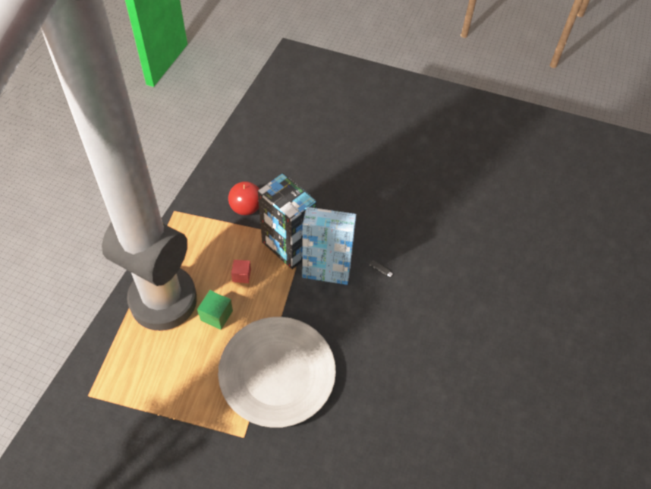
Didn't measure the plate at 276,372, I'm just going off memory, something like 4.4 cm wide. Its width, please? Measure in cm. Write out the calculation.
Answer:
Depth ~ 113.0 cm
Endpoints: (218, 372), (334, 372)
Apparent span = 334 - 218 = 116 px
Focal length ~ 660 px
Real span = depth * apparent span / focal length = 113.0 * 116 / 660 = 19.9 cm
